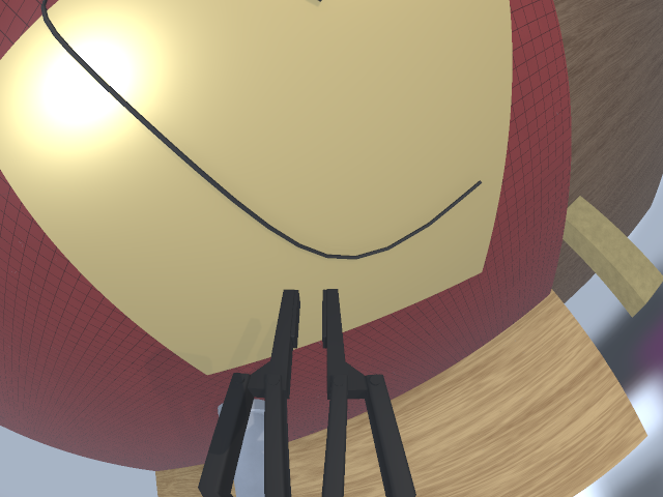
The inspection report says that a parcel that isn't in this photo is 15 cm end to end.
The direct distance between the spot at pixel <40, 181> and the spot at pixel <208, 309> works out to 17.2 cm.
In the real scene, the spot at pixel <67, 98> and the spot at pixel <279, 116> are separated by 12.8 cm, point to point.
